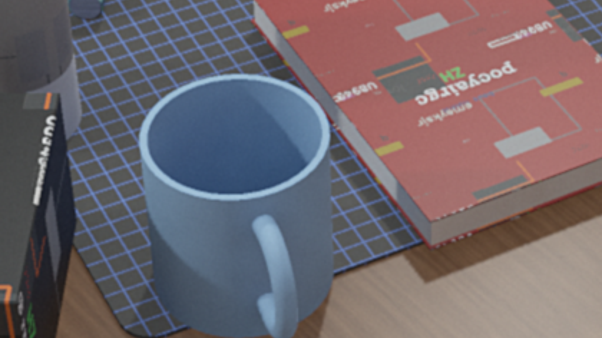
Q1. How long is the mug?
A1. About 11.8 cm.

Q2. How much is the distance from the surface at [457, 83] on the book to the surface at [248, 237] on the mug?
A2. About 18.5 cm.

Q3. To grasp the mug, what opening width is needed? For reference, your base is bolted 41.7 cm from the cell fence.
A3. About 8 cm.

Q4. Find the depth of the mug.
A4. About 98.5 cm.

